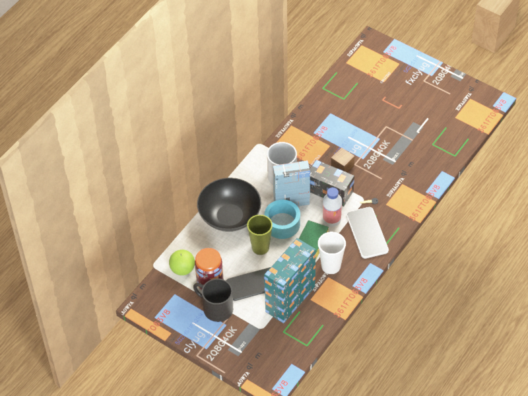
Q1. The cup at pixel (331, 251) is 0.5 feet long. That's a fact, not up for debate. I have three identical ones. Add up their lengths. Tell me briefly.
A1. That would be 1.5 feet.

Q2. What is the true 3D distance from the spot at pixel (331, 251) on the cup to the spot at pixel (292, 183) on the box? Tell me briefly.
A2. Straight line: 1 foot.

